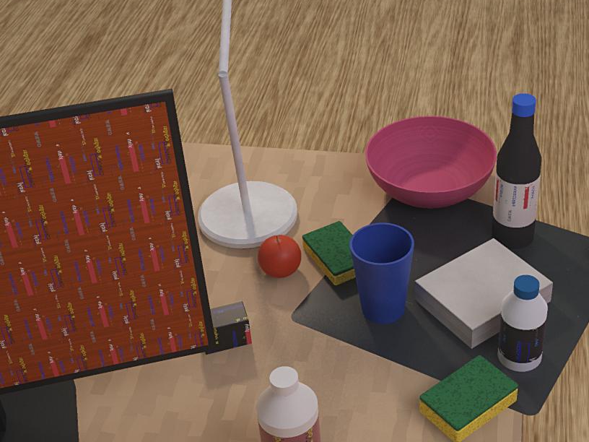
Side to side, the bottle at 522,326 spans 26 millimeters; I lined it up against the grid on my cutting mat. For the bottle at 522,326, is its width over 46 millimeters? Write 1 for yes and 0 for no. 0
